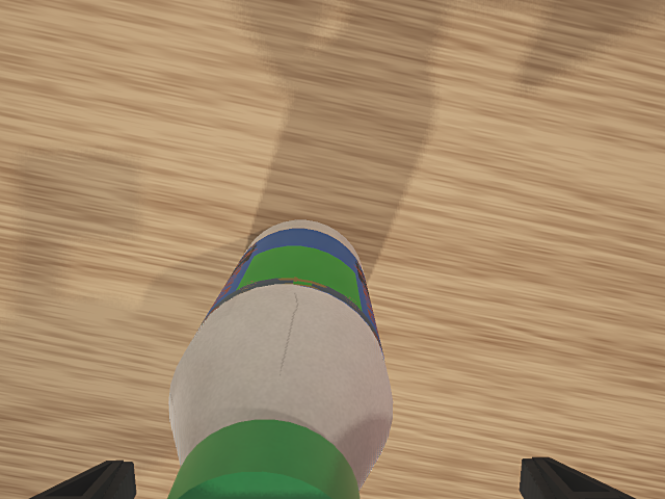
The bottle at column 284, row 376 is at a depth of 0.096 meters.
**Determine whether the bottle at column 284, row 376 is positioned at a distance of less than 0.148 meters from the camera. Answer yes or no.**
yes

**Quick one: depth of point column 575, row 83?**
0.194 meters

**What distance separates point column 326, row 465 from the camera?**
0.08 meters

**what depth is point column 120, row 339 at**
0.214 meters

